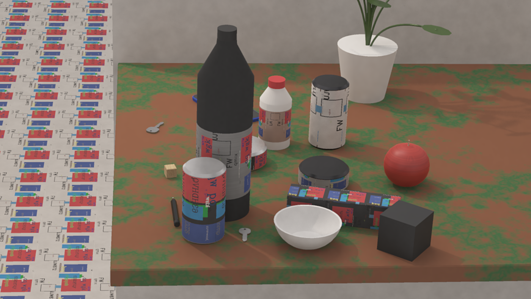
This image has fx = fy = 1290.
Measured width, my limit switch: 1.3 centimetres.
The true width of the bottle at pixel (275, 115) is 6 centimetres.
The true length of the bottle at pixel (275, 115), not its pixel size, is 13 centimetres.
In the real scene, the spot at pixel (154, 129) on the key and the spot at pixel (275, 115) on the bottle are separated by 23 centimetres, point to point.
